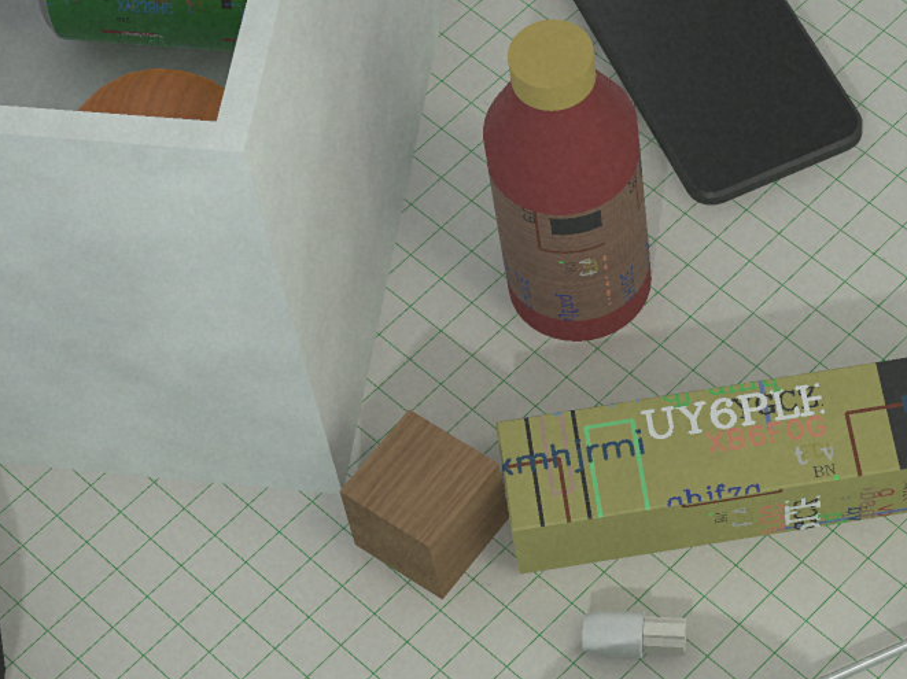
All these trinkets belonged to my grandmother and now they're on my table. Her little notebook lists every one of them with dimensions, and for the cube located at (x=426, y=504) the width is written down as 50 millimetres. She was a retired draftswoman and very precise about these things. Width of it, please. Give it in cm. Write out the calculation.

Real size = 5.0 cm (your figure)
Answer: 5.0 cm
